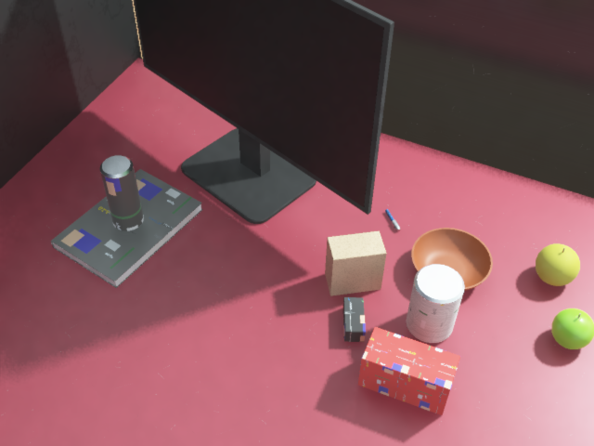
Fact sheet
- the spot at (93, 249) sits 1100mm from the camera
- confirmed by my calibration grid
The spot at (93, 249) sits 1100mm from the camera.
